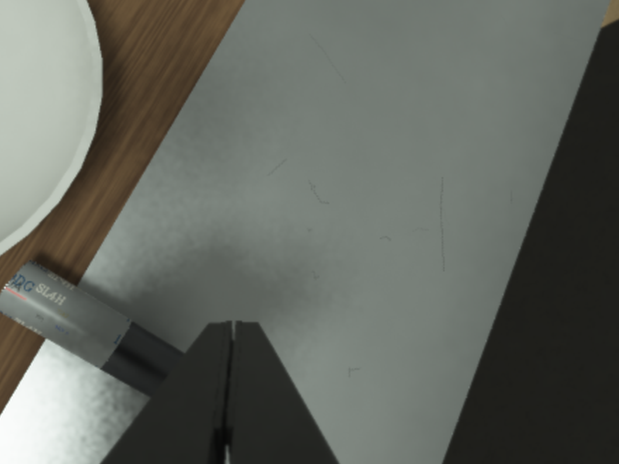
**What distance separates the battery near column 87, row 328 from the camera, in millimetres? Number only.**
173

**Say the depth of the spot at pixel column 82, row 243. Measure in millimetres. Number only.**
194

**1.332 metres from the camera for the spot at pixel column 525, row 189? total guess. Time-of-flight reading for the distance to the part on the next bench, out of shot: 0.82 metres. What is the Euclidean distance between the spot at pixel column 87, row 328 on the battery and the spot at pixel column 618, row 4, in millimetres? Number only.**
1756

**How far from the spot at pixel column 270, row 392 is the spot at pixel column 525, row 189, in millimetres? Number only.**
241

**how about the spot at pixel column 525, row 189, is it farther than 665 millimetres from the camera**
No.

